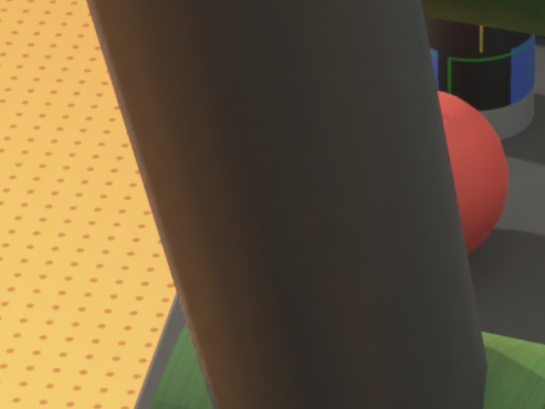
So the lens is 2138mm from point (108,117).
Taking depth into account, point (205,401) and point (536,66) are 379mm apart.
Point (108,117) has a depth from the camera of 2138mm.
